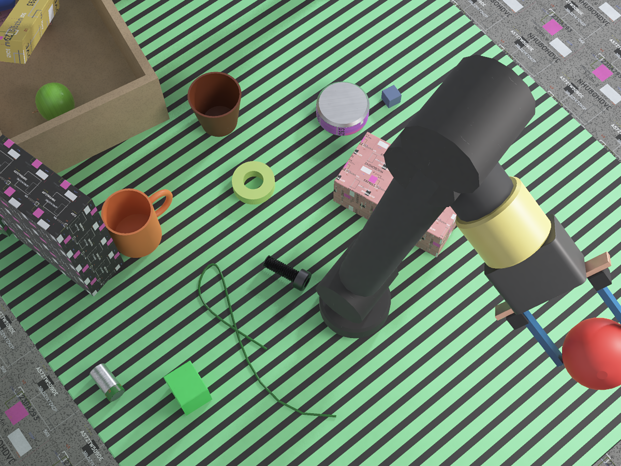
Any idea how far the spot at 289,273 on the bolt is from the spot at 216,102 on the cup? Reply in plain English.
I get 0.32 m.
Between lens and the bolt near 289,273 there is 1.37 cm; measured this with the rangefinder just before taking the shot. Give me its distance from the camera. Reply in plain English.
1.37 cm can't be right. It looks like about 1.37 m.
